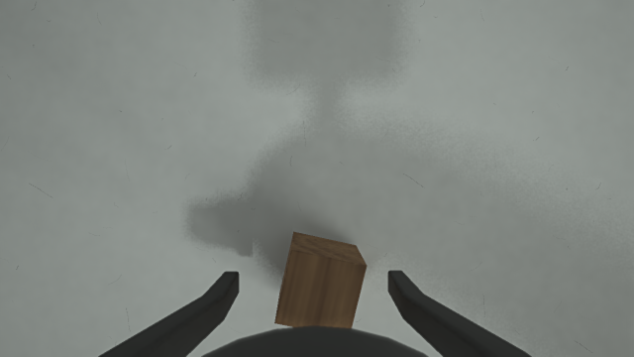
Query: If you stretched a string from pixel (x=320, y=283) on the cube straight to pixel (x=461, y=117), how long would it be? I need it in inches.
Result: roughly 5 inches
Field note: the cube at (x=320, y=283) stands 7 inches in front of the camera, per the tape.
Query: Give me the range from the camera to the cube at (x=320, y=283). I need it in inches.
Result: 7 inches
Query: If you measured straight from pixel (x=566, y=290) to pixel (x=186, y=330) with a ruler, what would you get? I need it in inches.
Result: roughly 9 inches
